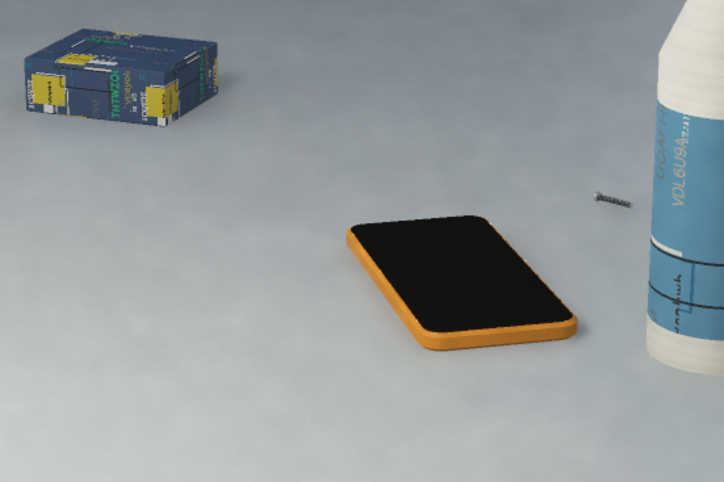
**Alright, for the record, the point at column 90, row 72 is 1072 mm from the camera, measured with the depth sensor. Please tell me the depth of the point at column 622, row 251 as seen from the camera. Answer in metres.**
Roughly 0.911 m.

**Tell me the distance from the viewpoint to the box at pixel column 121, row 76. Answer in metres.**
Roughly 1.067 m.

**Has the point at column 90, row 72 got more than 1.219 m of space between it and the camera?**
No.

